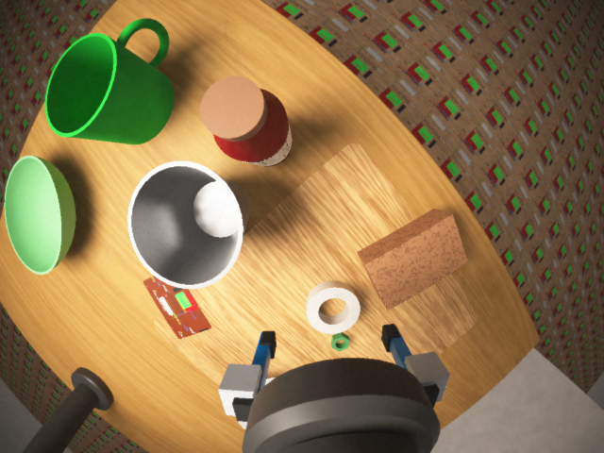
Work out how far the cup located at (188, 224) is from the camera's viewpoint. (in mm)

246 mm

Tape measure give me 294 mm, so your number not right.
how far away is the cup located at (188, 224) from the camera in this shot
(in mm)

294 mm

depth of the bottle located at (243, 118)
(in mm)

132 mm

